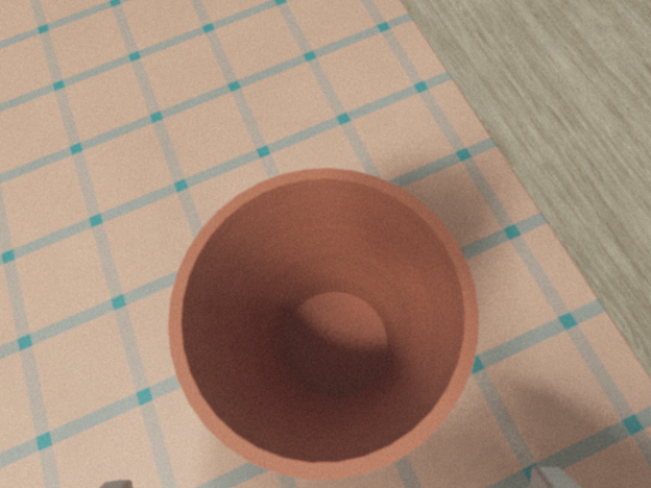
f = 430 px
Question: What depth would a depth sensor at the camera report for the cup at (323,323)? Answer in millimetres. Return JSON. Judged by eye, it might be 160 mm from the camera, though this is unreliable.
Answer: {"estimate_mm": 180}

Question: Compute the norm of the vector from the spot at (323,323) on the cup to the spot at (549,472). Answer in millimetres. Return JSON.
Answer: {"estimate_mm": 97}

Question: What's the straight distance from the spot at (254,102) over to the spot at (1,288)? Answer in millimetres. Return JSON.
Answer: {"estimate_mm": 148}

